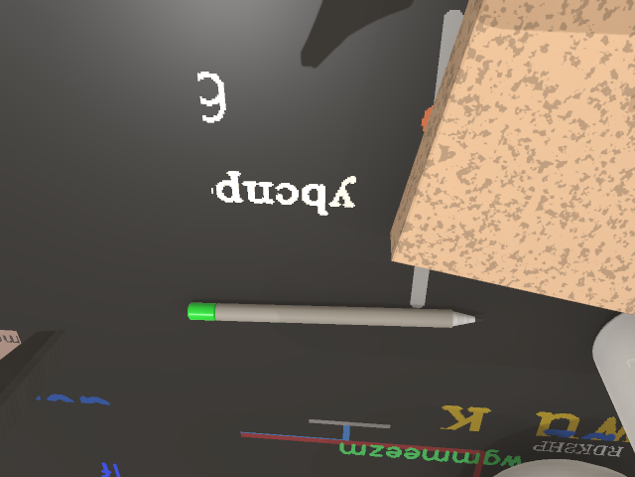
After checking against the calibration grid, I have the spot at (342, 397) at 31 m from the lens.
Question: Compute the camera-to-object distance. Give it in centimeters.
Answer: About 31 cm, going by the photo. Is 31 m a typo?

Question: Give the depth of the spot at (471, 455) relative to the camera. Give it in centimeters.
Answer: about 33 cm

